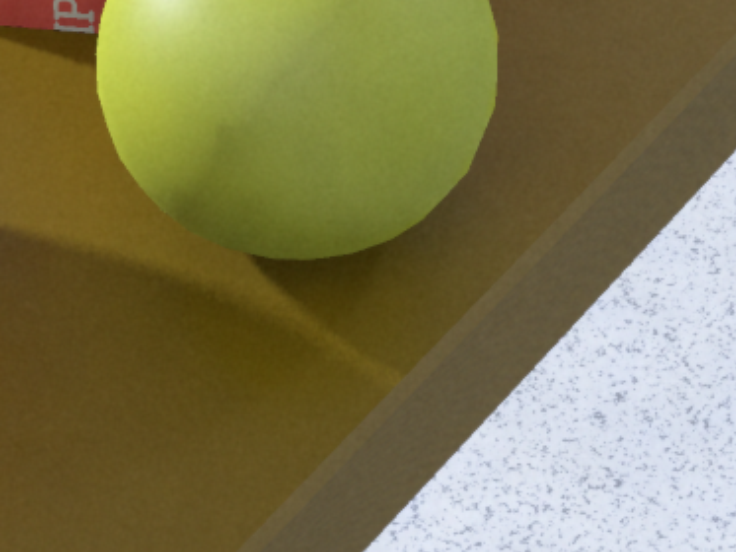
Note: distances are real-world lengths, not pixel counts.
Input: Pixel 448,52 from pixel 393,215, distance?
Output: About 2.8 centimeters.
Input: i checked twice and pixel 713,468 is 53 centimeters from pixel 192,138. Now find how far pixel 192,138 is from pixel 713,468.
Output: 53 centimeters.
